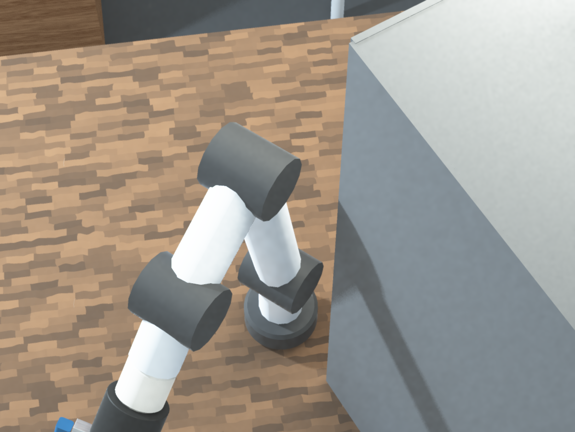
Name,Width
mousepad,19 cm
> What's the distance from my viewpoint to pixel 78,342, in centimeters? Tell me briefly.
The range from the camera to pixel 78,342 is 156.8 cm.
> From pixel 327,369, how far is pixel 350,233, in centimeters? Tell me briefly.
In the real scene, pixel 327,369 and pixel 350,233 are separated by 34.5 cm, point to point.
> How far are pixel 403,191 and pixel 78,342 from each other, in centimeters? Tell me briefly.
The 3D distance between pixel 403,191 and pixel 78,342 comes to 64.7 cm.
